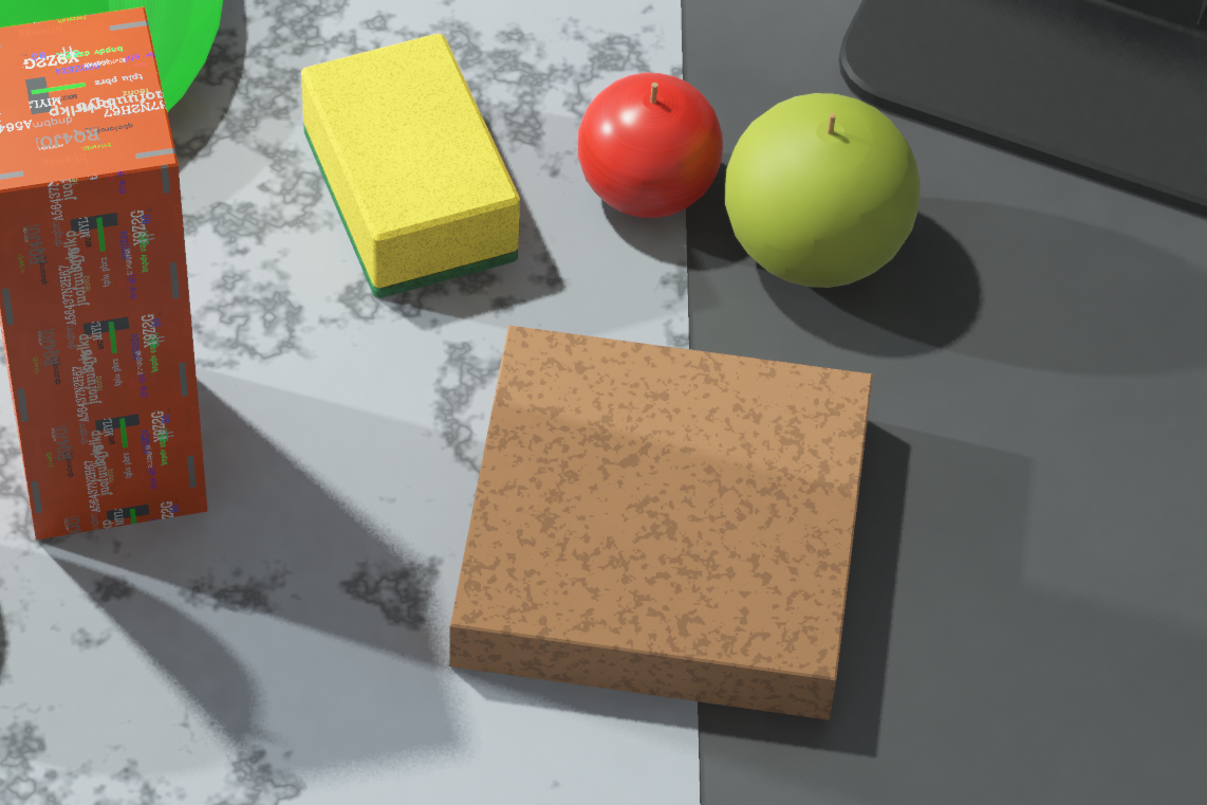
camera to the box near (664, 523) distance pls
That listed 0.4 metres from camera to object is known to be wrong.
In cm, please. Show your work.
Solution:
Real span ≈ 14.5 cm
Edge pixels: (475, 494), (851, 547)
Apparent span = √((851 - 475)² + (547 - 494)²) = 380 px
Focal length ≈ 3690 px
Distance from the camera = focal length · real span / apparent span = 3690 · 14.5 / 380 = 140.8 cm
